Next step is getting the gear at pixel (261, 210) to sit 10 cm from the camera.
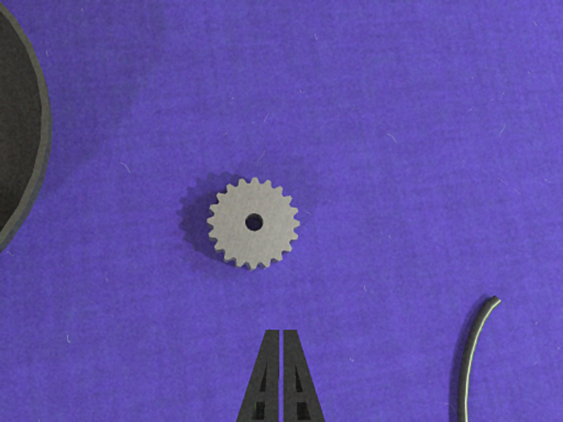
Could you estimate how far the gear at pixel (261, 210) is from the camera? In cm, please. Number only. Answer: 23.9
